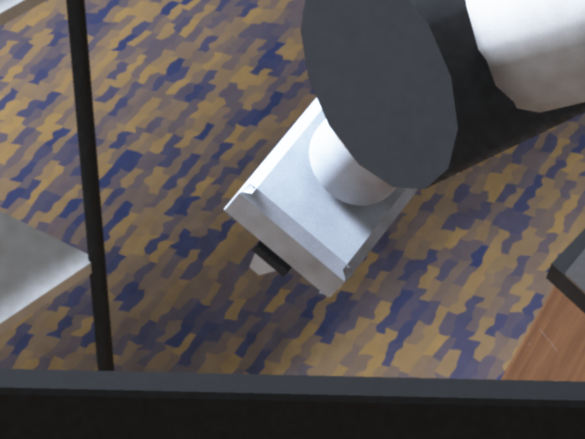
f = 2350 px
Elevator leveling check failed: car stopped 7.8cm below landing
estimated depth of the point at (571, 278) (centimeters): 116.5
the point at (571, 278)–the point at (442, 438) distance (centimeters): 70
